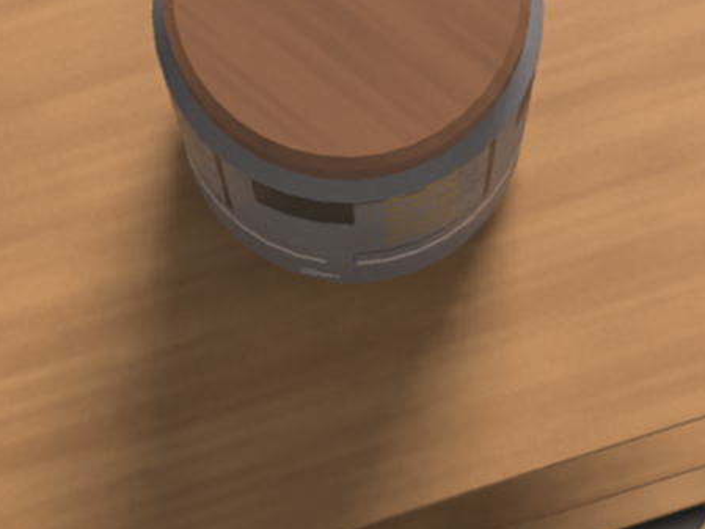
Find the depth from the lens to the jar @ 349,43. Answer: The jar @ 349,43 sits about 65.4 cm away.
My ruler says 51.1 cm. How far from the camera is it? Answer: Using the given value, 51.1 cm.
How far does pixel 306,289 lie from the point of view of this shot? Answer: That's 60.7 cm.
